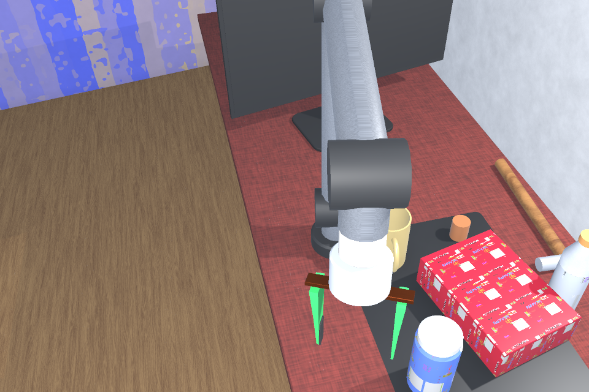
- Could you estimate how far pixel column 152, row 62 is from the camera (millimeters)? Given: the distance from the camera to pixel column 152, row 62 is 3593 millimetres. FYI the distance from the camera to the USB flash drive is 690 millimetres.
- 3593 millimetres
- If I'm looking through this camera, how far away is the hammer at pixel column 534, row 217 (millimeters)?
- 1339 millimetres
